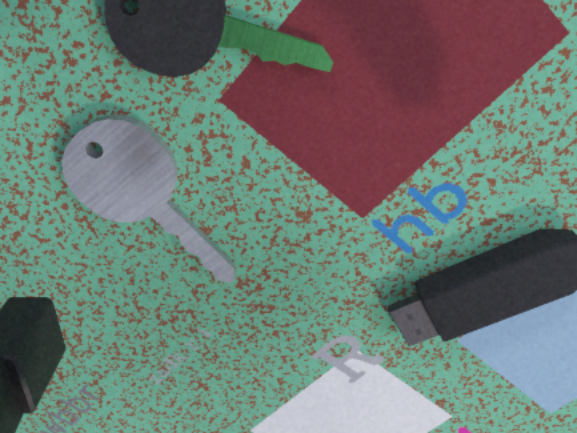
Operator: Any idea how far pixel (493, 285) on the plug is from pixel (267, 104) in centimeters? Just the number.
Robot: 7.2
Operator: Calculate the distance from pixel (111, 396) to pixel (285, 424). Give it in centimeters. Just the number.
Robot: 5.8
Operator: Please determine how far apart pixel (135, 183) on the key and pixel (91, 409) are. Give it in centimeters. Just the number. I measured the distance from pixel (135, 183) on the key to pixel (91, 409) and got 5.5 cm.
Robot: 5.5
